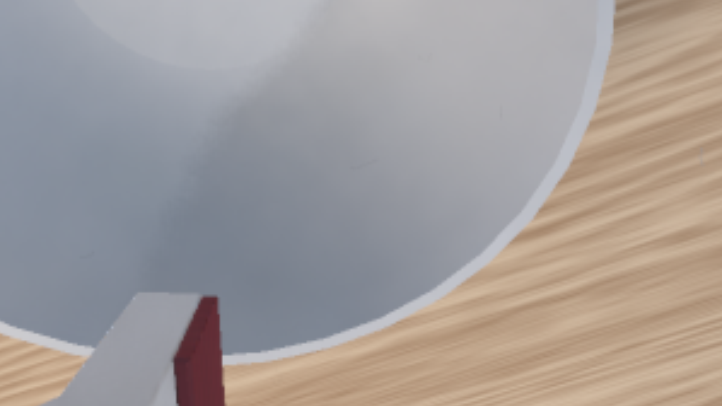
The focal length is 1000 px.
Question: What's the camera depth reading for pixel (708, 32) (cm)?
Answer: 23.3 cm.

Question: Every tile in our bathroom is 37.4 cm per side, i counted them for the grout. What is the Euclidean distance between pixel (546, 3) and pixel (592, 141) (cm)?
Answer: 6.8 cm.

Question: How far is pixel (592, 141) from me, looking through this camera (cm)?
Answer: 25.1 cm.

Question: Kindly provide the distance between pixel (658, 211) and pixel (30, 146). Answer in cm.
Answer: 15.9 cm.

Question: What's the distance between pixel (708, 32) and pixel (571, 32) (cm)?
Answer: 6.5 cm.

